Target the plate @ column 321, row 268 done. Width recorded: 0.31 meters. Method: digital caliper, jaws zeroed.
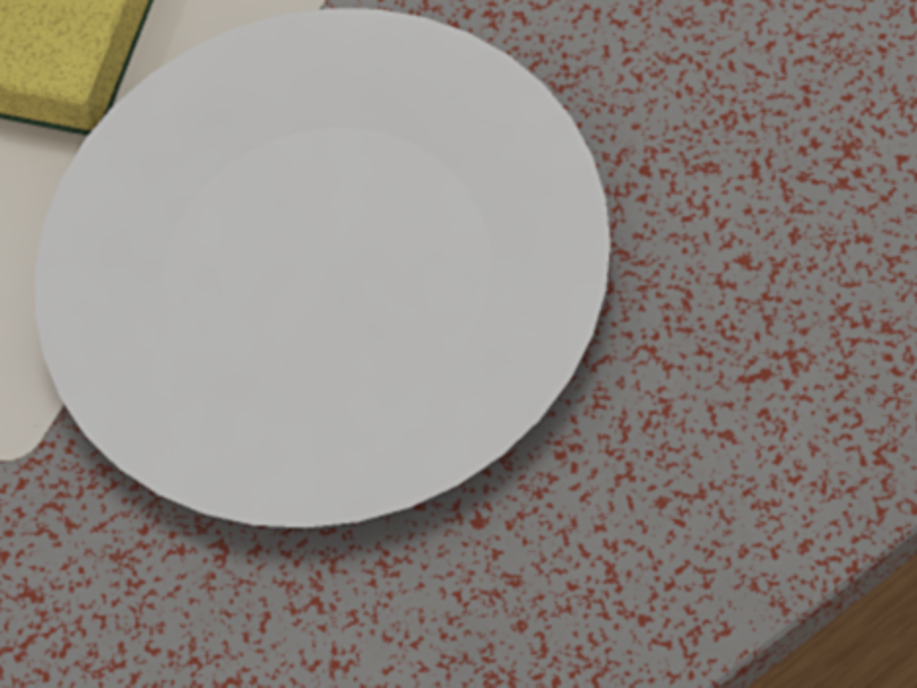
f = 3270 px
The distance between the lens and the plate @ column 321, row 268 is 1.77 meters.
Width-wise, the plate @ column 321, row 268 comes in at 0.31 meters.
